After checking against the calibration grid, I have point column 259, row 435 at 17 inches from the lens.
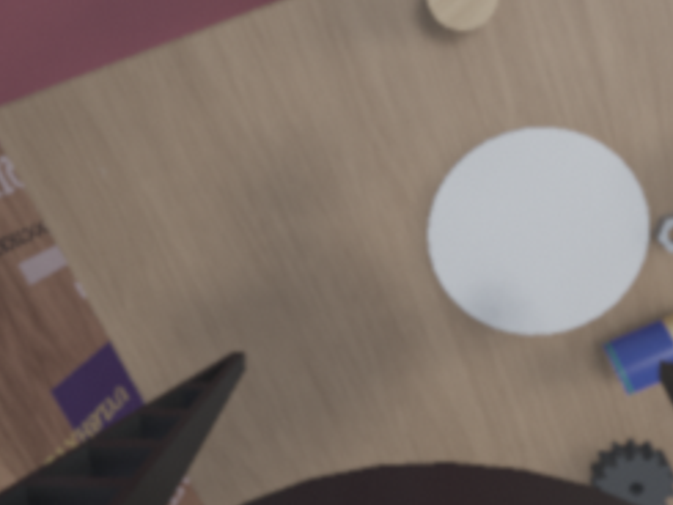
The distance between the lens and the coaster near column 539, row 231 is 13 inches.
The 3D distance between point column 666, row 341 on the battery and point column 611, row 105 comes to 6 inches.
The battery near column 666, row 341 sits 12 inches from the camera.
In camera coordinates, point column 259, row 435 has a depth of 17 inches.
